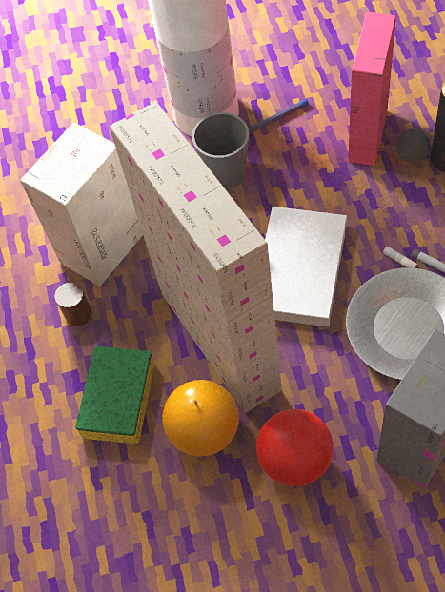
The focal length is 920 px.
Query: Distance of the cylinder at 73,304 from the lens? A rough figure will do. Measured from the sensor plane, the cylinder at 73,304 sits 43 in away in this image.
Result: 43 in.
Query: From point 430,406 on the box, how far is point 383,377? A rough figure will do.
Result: 8 in.
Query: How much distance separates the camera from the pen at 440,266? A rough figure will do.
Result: 44 in.
